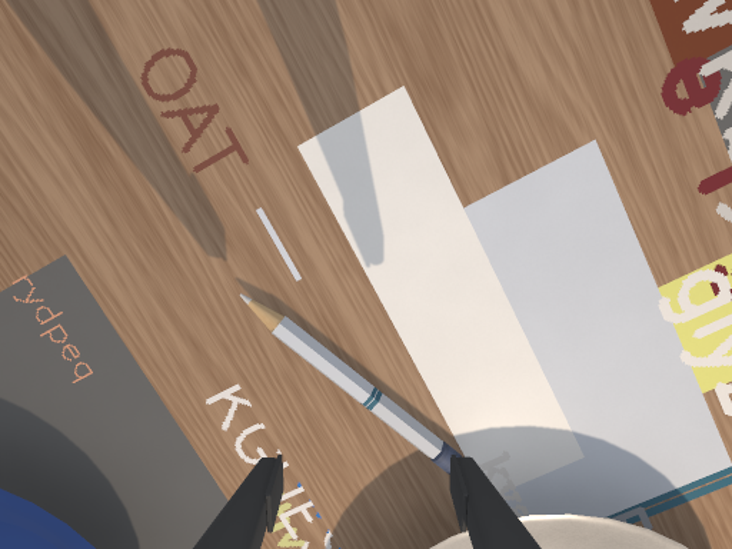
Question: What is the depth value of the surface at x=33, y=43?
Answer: It's 13.3 cm away.

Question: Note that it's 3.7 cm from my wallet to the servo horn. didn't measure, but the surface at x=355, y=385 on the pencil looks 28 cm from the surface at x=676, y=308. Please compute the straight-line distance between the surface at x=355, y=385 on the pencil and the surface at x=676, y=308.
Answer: ~10.9 cm

